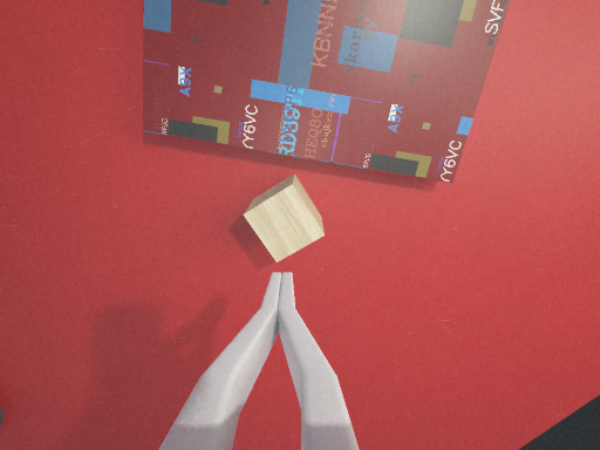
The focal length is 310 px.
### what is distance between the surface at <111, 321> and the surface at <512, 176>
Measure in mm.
about 406 millimetres

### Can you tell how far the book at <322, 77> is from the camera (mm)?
about 223 millimetres

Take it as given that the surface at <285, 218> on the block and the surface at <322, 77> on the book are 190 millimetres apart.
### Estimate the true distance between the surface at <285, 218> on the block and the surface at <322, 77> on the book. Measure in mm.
190 millimetres

